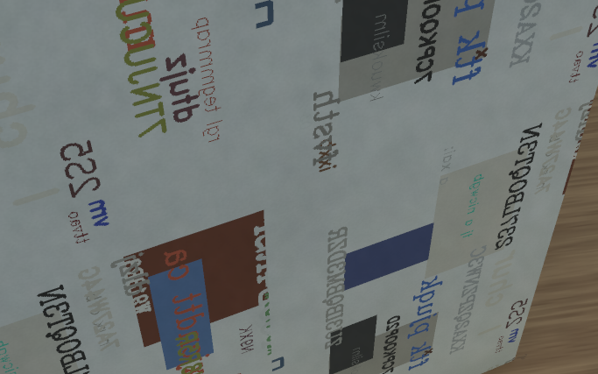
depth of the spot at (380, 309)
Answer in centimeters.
30.7 centimeters
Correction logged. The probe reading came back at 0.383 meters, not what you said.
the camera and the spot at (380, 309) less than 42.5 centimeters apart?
yes
